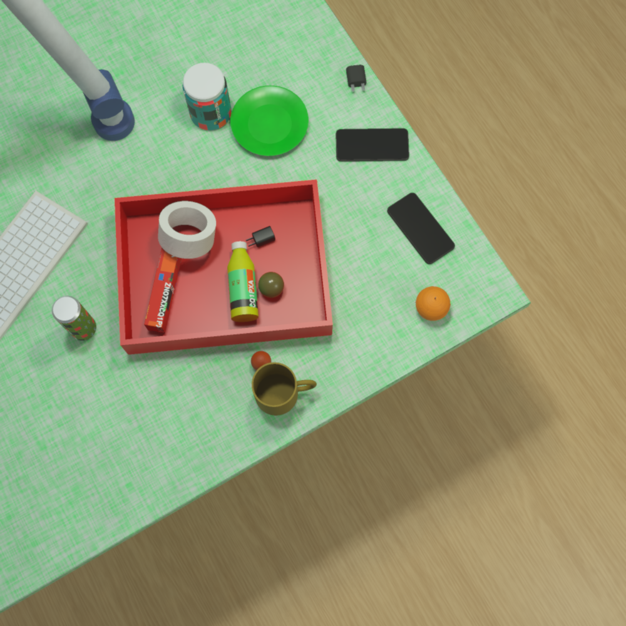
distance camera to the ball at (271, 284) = 1.76 m
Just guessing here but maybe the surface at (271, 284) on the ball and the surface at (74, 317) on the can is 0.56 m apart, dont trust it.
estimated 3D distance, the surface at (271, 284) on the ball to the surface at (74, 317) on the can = 0.37 m
